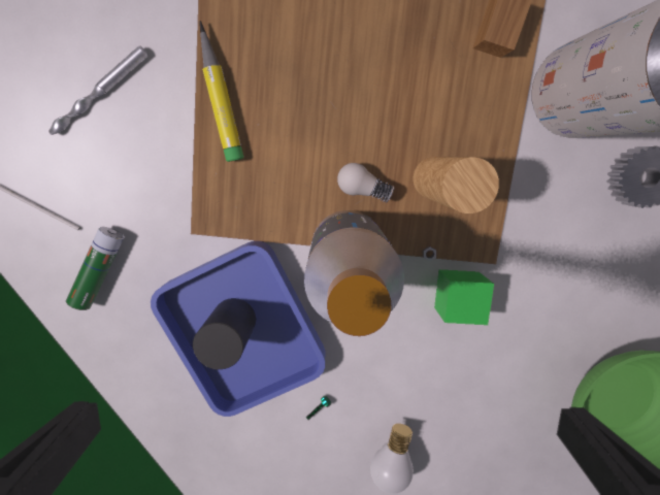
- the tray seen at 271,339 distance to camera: 34.4 centimeters
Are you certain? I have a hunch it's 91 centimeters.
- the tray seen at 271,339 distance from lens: 34.4 centimeters
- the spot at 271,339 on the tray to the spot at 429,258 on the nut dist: 14.1 centimeters
